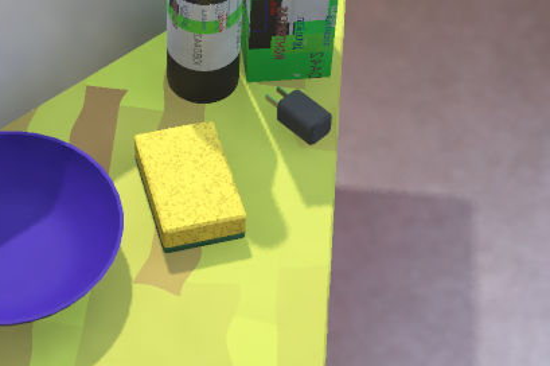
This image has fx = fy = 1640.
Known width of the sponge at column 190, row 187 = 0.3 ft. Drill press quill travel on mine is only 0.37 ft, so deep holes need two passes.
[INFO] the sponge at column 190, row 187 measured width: 0.3 ft
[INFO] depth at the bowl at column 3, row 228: 5.7 ft
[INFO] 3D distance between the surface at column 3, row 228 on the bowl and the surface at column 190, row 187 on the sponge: 0.7 ft
